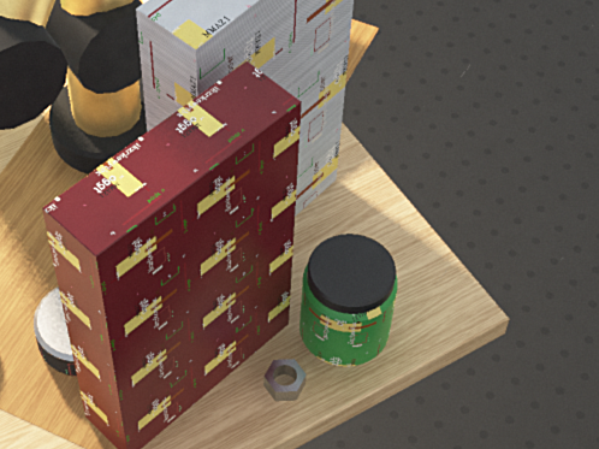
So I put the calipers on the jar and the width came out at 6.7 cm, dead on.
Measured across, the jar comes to 6.7 cm.
